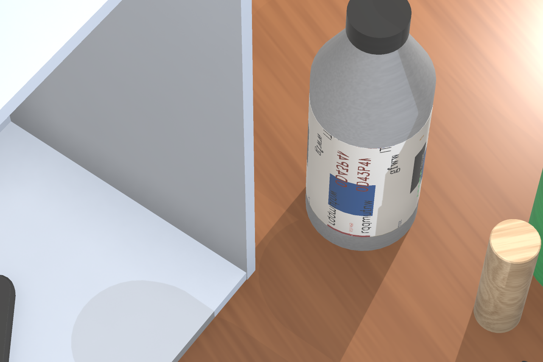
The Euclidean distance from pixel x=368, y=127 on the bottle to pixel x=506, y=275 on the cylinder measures 4 inches.
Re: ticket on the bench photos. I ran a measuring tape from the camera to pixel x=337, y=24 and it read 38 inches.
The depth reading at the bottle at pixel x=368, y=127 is 31 inches.
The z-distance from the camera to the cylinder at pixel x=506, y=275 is 31.8 inches.
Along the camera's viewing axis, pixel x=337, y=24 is 38 inches out.
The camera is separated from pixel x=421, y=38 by 37.8 inches.
